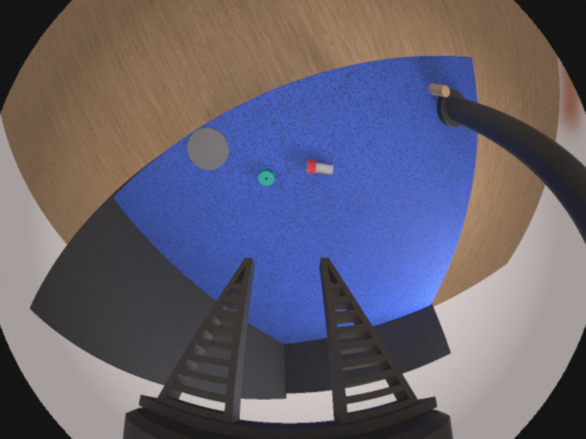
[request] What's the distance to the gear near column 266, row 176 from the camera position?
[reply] 38 cm
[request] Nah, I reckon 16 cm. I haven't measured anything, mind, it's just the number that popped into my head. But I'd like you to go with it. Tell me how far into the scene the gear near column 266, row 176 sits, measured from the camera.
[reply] 38 cm
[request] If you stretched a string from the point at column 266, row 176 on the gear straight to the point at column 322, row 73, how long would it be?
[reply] 23 cm
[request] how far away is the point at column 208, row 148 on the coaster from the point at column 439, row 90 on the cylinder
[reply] 47 cm
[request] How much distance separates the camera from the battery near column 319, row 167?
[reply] 36 cm
